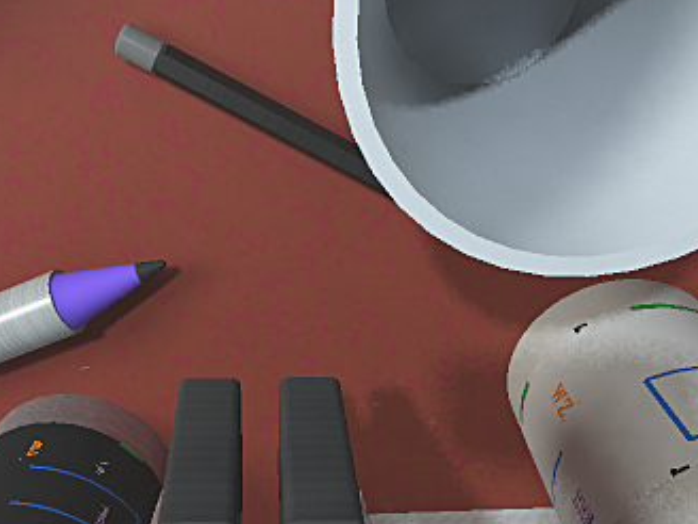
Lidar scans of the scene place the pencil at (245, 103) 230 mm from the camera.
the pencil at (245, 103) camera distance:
230 mm.
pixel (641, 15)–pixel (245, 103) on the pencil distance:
110 mm.
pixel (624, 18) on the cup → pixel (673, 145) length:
55 mm.
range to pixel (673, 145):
164 mm.
